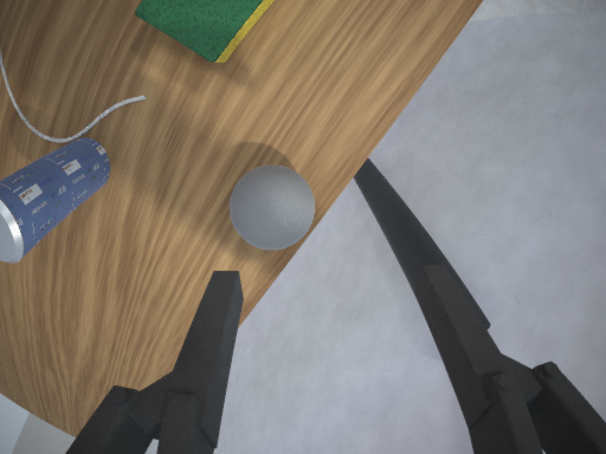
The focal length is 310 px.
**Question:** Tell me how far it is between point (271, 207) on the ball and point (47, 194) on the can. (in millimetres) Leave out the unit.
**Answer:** 160

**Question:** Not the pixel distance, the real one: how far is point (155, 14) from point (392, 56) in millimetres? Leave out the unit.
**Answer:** 181

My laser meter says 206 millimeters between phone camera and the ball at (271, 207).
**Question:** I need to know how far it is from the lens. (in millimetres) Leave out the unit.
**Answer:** 206

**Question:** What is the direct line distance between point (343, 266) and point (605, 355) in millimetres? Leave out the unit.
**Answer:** 657

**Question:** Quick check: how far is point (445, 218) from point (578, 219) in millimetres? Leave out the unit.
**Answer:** 271

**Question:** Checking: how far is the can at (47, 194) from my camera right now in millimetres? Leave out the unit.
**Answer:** 159

